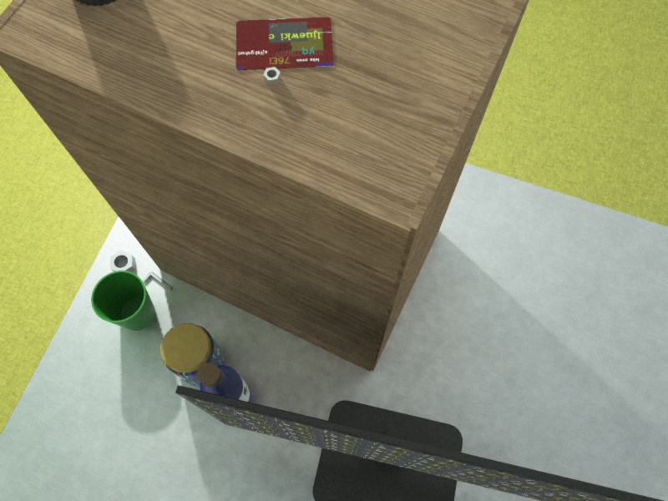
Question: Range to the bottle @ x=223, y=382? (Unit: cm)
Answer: 86.4 cm

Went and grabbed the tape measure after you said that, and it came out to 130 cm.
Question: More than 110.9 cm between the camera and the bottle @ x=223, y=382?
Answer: Yes

